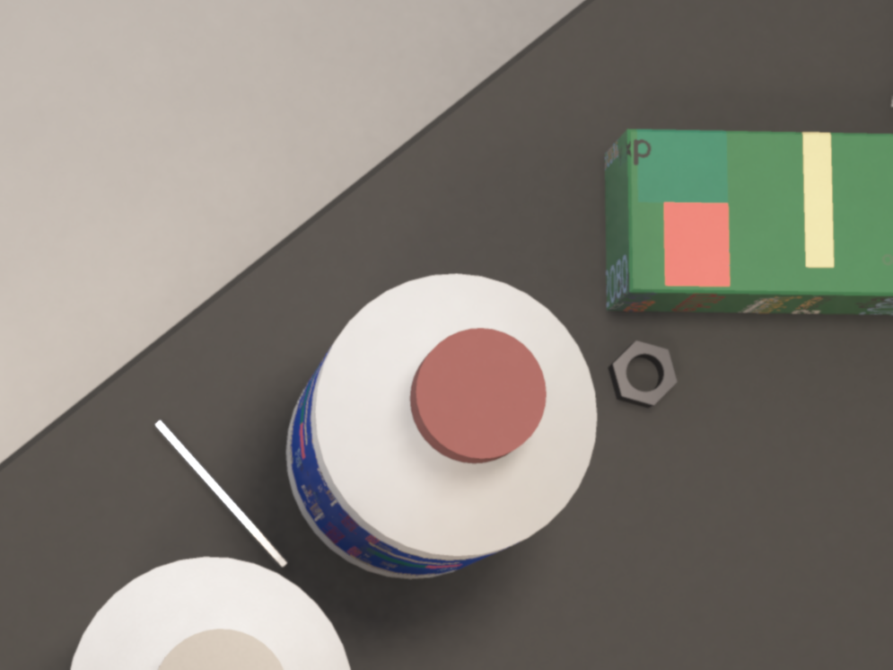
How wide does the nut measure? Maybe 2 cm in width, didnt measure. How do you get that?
Distance ≈ 80.7 cm
Edge pixels: (618, 399), (667, 349)
Apparent size = √((667 - 618)² + (399 - 349)²) = 70 px
Focal length ≈ 2920 px
Physical size = distance × apparent size / focal length = 80.7 × 70 / 2920 = 1.9 cm
